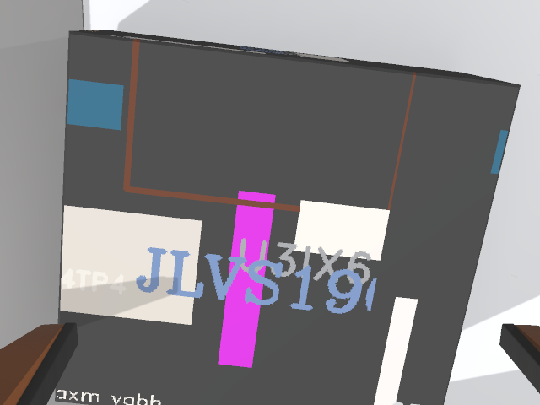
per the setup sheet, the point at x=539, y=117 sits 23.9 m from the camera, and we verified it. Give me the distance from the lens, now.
About 23.9 cm, going by the photo. Is 23.9 m a typo?
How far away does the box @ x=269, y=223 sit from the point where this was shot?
18.9 cm
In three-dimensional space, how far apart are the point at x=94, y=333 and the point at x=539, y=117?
18.1 cm
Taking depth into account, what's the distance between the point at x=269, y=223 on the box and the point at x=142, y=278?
4.4 cm
